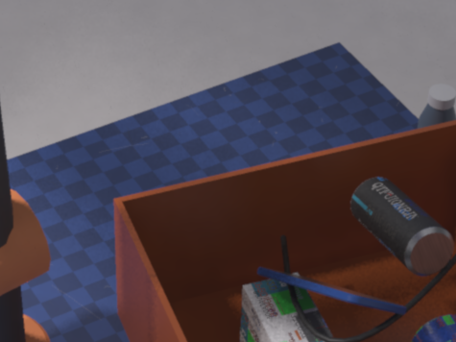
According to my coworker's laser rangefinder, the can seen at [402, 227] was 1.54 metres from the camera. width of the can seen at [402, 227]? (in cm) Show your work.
Depth = 154.0 cm (your figure)
Endpoints: (384, 244), (420, 207)
Apparent size = √((420 − 384)² + (244 − 207)²) = 52 px
Focal length ≈ 1630 px
Actual size = depth × apparent size ÷ focal length = 154.0 × 52 ÷ 1630 = 4.9 cm
